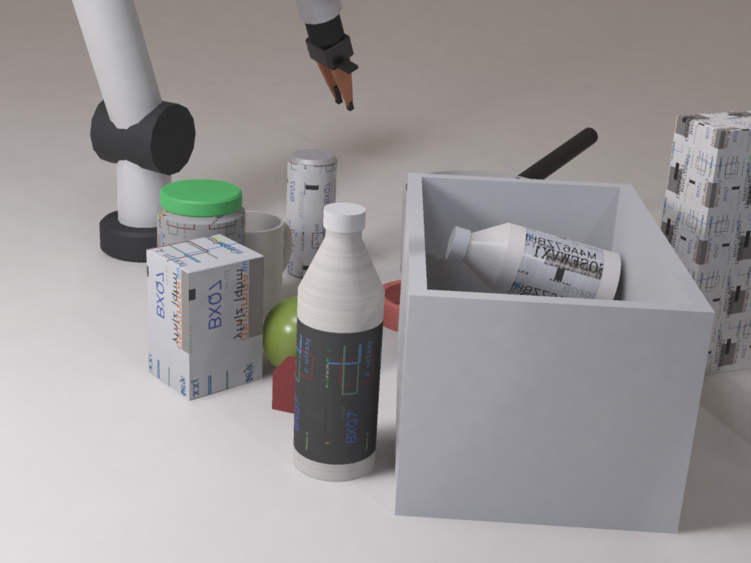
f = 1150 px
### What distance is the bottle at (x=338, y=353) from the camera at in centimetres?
About 82.4cm from the camera.

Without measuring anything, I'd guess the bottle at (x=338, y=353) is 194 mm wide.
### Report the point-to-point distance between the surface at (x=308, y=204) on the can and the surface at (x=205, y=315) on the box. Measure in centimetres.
That's roughly 29.4cm.

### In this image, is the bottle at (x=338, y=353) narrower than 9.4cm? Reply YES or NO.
YES

